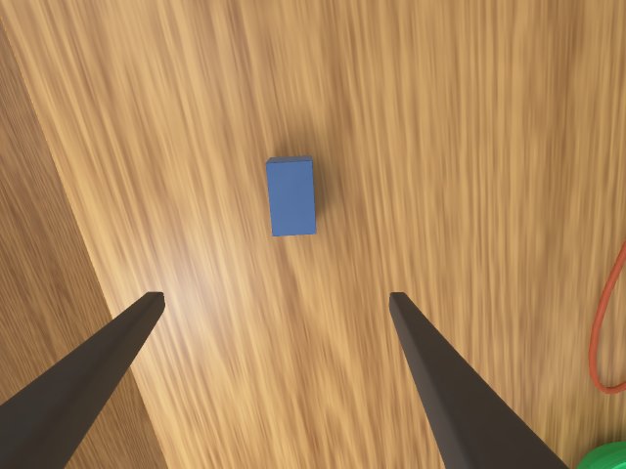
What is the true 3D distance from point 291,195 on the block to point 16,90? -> The distance is about 99.3 centimeters.
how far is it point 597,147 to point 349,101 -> The distance is about 17.5 centimeters.
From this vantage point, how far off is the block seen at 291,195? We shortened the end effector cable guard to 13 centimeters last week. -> Looks like 23.3 centimeters.
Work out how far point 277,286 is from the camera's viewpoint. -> Depth: 28.6 centimeters.
